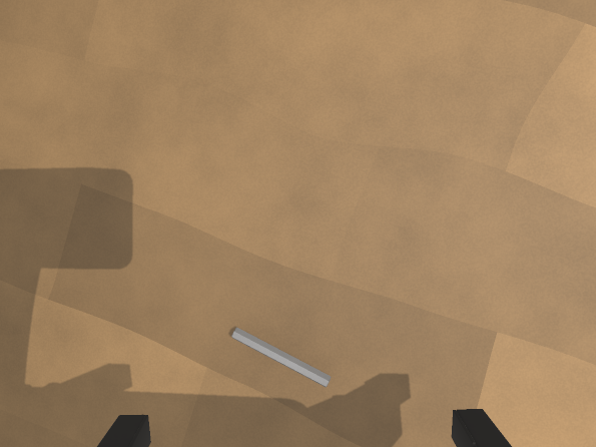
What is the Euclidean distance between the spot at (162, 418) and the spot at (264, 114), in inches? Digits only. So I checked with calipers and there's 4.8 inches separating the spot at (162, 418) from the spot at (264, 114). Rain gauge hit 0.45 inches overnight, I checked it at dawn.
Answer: 4.8
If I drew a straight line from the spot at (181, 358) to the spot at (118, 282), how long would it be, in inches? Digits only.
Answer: 1.5
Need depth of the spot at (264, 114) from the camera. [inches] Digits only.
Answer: 6.1
